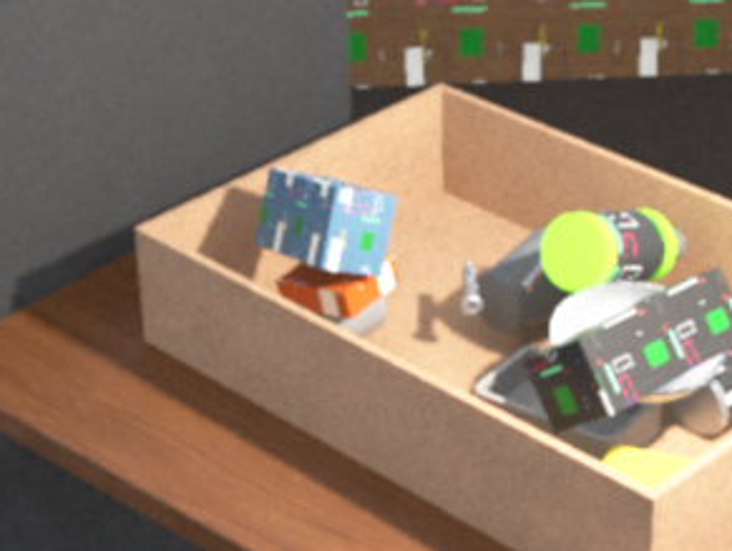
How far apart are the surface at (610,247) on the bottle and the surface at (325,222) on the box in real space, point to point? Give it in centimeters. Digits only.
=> 25
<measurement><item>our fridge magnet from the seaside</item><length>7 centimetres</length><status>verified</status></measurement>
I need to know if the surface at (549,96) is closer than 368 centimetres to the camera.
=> no
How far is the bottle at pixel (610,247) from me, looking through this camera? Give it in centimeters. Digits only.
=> 193
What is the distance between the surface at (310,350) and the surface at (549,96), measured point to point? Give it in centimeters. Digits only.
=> 280
